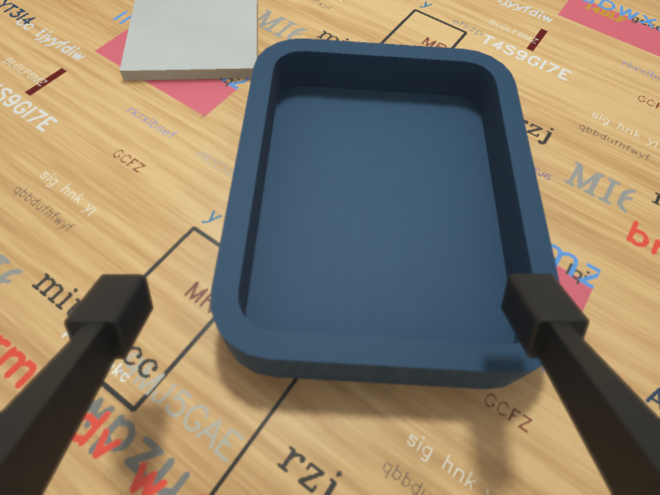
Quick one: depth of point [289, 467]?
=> 0.13m
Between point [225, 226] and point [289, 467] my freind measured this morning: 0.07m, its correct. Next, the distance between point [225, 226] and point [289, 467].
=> 0.07m
